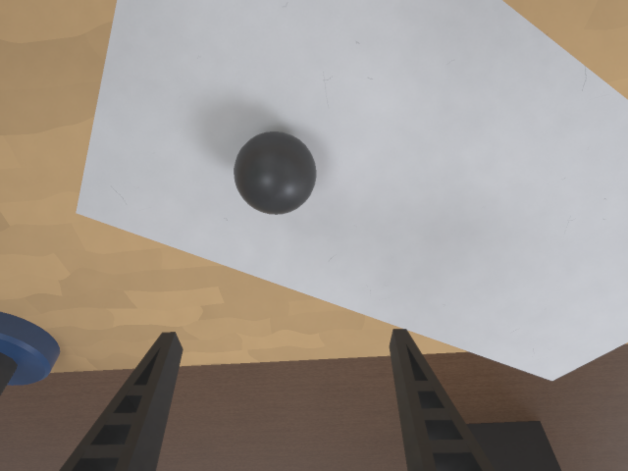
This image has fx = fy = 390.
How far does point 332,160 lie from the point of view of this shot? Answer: 22.1 cm
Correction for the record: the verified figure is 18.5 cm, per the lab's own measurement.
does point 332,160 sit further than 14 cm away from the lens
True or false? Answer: True
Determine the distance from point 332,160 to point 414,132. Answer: 4 cm
